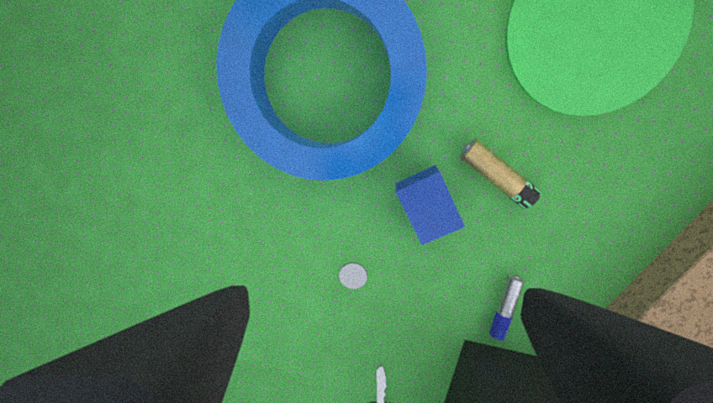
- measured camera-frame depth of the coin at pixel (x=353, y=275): 0.25 m.
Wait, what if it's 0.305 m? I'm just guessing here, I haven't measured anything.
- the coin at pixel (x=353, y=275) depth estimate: 0.25 m.
